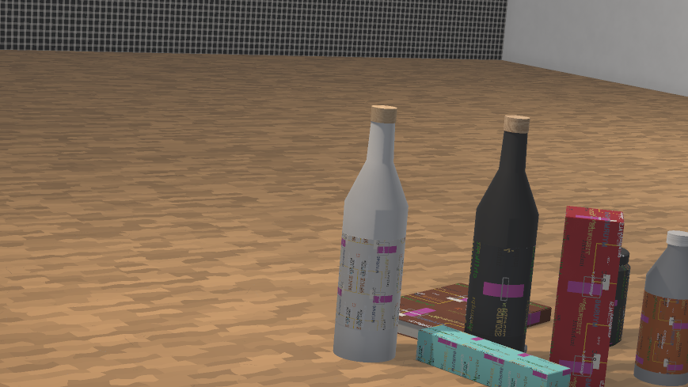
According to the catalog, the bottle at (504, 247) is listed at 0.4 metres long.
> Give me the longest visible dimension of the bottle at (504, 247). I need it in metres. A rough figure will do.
0.4 metres.
